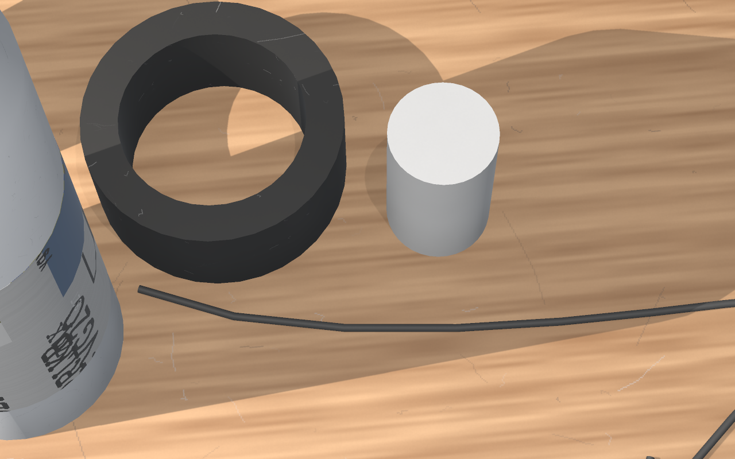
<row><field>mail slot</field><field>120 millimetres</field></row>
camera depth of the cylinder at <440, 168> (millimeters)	706
